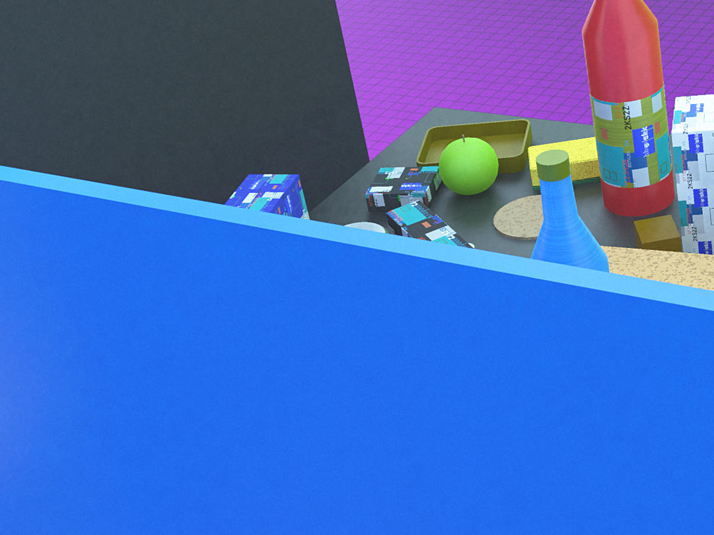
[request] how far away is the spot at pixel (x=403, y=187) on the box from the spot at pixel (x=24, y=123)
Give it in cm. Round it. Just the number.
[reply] 49
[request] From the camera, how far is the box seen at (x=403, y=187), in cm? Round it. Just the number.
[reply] 195
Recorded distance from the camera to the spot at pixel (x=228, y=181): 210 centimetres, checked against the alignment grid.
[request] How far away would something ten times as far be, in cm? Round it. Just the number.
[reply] 2100
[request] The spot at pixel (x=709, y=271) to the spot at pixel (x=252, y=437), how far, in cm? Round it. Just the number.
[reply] 56
